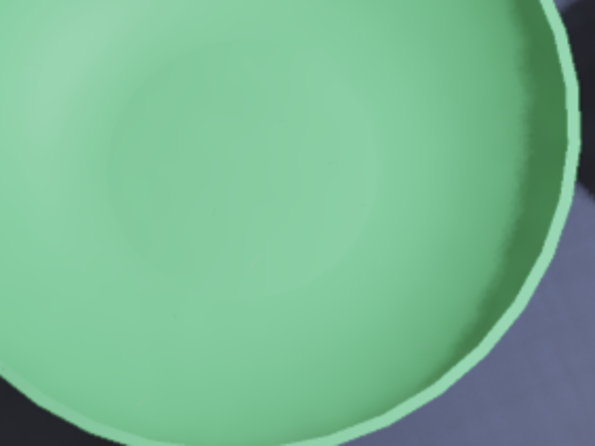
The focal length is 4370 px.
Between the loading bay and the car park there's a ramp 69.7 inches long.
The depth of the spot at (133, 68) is 46.7 inches.
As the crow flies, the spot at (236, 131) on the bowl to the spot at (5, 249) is 2.8 inches.
